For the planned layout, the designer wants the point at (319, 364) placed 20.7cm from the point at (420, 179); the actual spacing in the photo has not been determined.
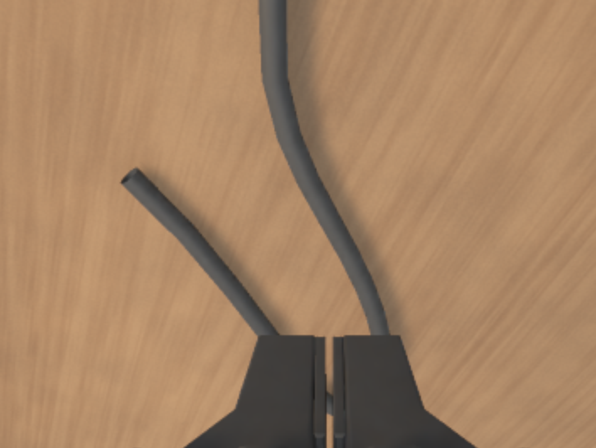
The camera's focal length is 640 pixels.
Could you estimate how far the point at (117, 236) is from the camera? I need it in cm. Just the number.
21
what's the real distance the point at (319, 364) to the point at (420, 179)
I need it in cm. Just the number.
11.3
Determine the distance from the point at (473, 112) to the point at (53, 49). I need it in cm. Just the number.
11.2
